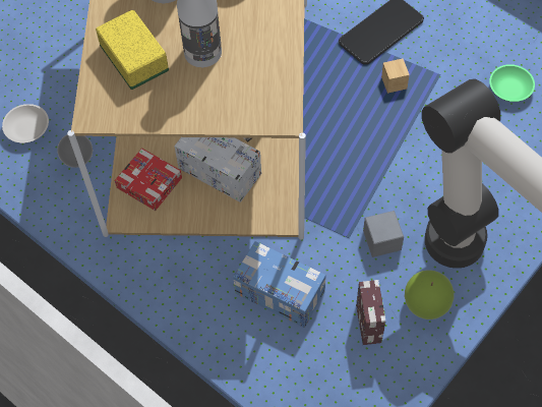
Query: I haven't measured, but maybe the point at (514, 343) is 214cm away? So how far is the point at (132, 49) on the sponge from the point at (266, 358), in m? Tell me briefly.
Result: Roughly 0.51 meters in a straight line.
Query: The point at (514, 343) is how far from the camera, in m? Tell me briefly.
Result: 2.52 meters from the camera.
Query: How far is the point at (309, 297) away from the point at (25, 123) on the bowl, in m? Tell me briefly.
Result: About 0.61 meters.
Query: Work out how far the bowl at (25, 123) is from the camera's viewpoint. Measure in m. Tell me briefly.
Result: The depth is 1.82 meters.
